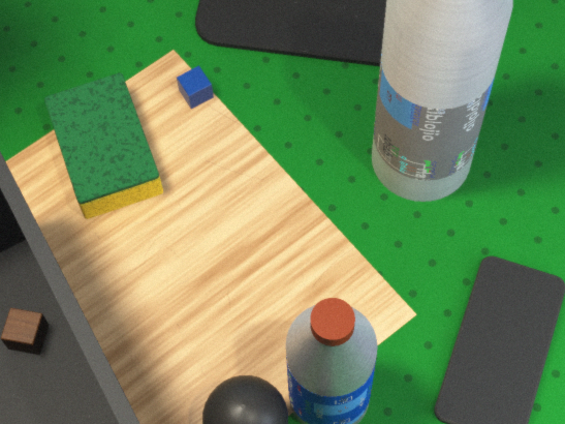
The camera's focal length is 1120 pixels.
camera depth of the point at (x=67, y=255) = 38.1 inches.
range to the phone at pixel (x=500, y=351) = 36 inches.
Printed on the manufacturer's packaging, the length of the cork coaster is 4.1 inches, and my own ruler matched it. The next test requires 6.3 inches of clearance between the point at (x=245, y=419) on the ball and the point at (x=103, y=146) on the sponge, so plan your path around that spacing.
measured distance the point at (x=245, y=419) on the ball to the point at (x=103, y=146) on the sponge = 11.1 inches.
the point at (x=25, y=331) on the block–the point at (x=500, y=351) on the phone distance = 15.2 inches.
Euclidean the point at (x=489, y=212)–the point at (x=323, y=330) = 11.3 inches.
